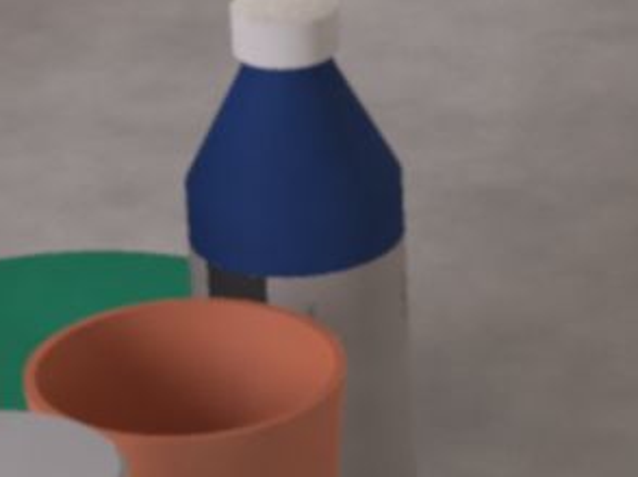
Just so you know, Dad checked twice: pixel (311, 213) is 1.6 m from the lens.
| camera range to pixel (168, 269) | 1.82 m |
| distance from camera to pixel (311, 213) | 1.6 m |
